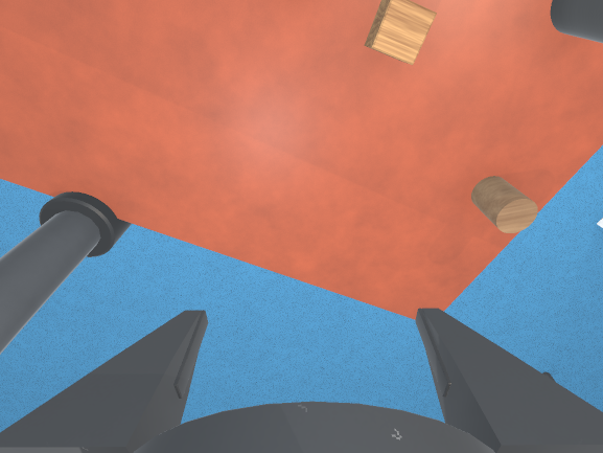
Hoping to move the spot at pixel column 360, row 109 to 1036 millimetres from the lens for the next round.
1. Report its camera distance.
It's 368 millimetres away.
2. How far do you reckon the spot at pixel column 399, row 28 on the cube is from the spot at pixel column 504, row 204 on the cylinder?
About 218 millimetres apart.
